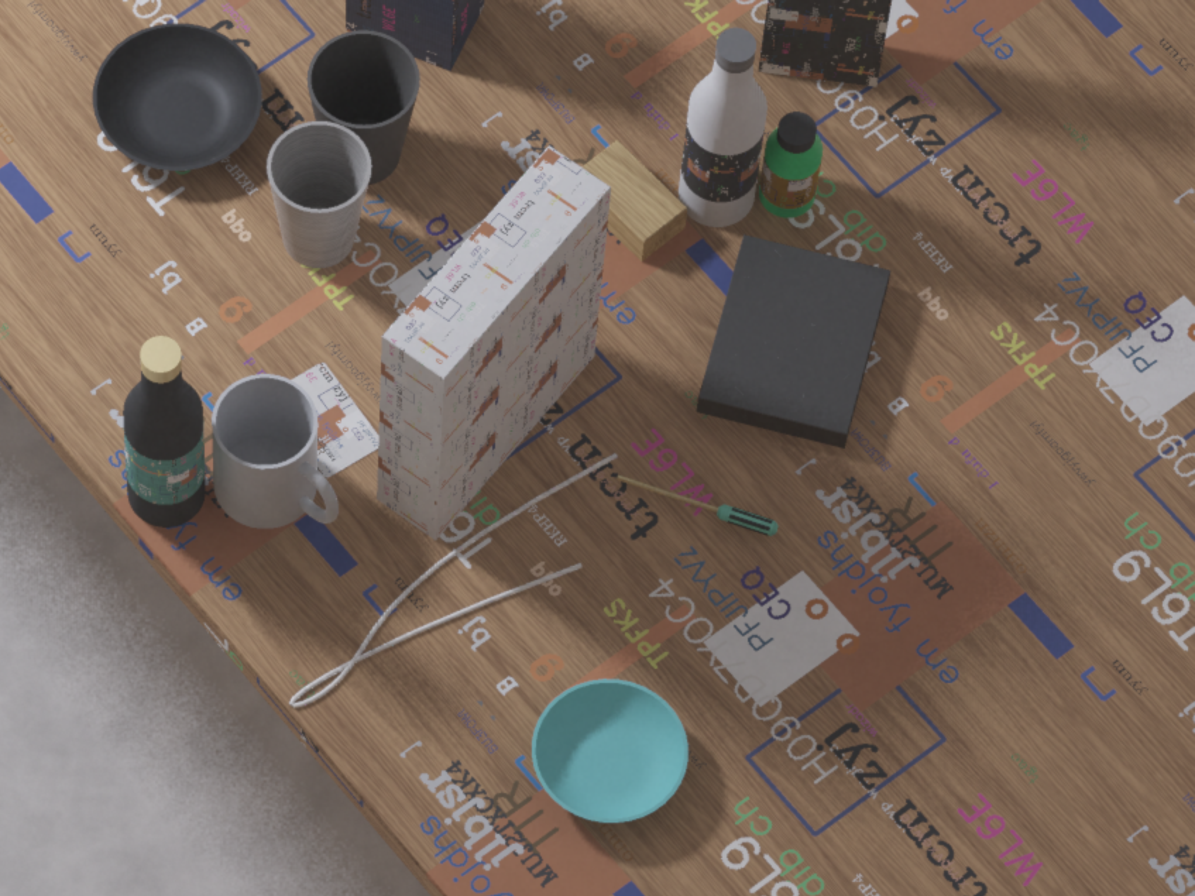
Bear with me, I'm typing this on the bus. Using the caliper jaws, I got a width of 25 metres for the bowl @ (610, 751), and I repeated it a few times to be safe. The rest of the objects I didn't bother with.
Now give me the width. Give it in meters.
I think there's been a mix-up: it looks like 0.12 metres, not 25 metres.
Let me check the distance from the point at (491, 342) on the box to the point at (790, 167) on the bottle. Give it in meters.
0.38 metres
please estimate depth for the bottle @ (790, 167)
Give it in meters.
4.63 metres
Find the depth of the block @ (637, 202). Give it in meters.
4.67 metres
